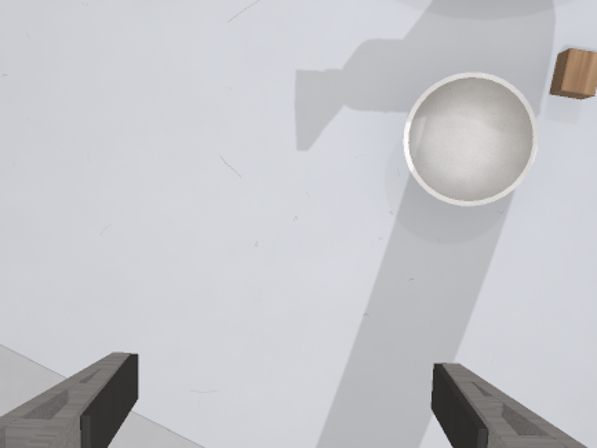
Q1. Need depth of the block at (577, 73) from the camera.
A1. 351 millimetres.

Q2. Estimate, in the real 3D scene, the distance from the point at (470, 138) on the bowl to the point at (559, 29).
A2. 86 millimetres.

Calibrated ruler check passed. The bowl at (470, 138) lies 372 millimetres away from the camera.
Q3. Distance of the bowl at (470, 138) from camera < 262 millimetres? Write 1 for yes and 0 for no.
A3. 0

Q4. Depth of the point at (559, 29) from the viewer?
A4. 369 millimetres.

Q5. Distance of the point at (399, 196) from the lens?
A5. 380 millimetres.

